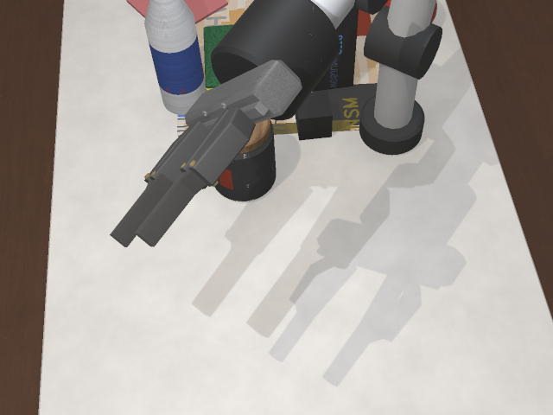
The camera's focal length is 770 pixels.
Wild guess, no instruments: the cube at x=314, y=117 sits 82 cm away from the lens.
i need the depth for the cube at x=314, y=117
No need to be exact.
95 cm
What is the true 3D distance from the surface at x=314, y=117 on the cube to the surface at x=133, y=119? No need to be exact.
25 cm
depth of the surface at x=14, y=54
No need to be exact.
225 cm
